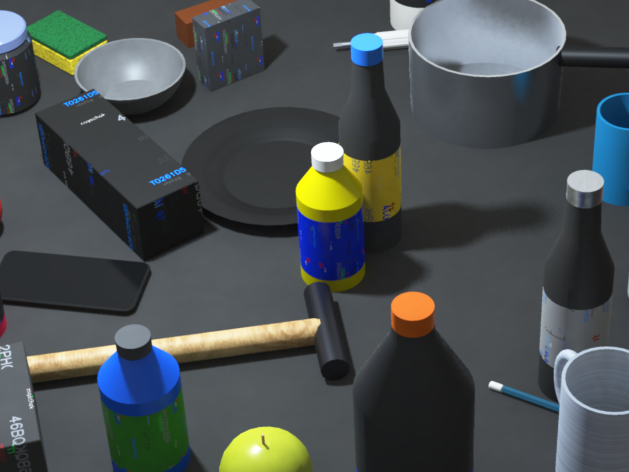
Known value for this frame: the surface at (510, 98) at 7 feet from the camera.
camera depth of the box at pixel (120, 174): 7 feet
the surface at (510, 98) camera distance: 7 feet
